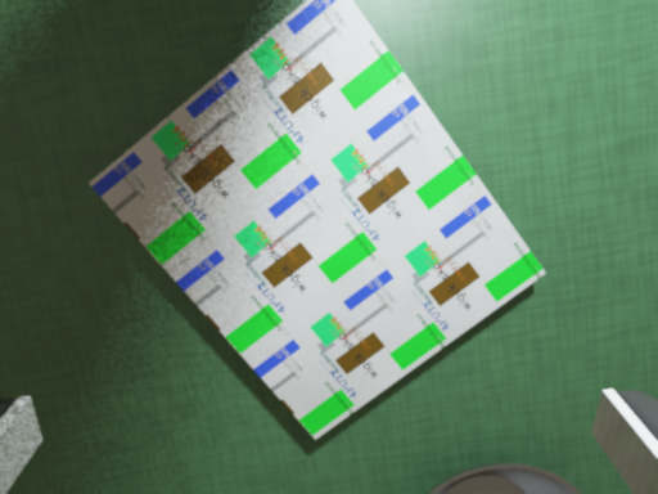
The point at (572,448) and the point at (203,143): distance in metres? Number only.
0.329
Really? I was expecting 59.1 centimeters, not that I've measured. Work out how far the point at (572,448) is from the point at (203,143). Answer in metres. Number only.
0.329
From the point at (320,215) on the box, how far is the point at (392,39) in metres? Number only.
0.114
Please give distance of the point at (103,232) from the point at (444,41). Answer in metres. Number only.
0.242
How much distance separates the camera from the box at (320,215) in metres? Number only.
0.299
